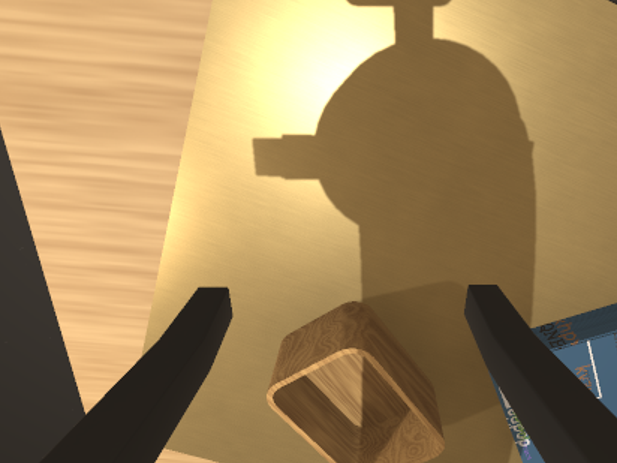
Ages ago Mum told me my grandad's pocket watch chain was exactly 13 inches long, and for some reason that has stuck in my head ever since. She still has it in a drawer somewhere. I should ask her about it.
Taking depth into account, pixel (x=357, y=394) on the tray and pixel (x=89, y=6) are 11 inches apart.
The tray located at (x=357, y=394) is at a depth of 12 inches.
